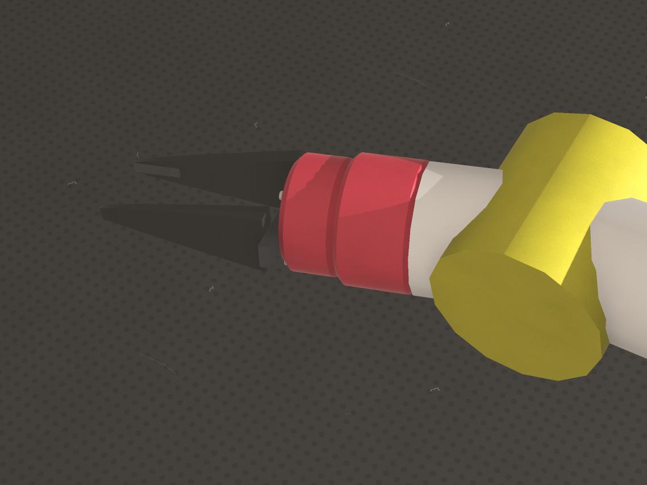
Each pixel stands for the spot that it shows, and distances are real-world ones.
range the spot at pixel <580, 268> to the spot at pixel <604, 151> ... 0.071 meters
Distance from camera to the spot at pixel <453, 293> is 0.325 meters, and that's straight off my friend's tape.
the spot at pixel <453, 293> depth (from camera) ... 0.325 meters
